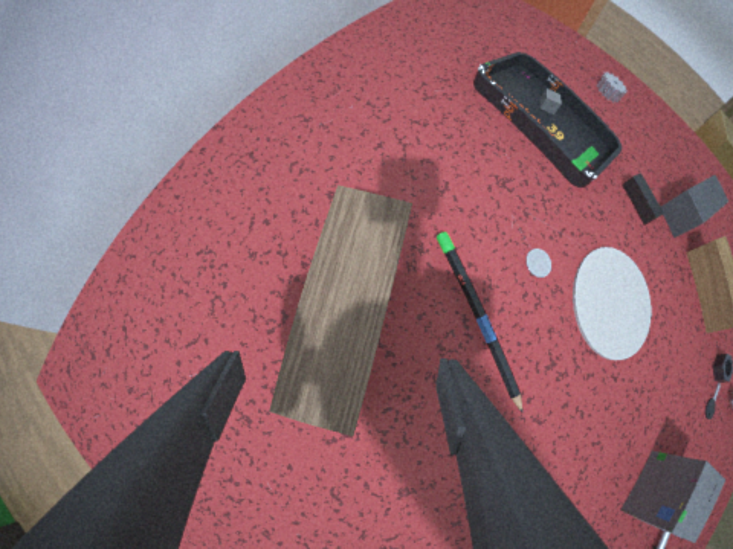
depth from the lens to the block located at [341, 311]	159 millimetres
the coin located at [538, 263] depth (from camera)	233 millimetres
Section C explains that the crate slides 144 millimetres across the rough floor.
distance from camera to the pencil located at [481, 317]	215 millimetres
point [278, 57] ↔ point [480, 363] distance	478 millimetres
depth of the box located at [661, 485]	150 millimetres
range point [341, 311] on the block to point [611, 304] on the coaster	235 millimetres
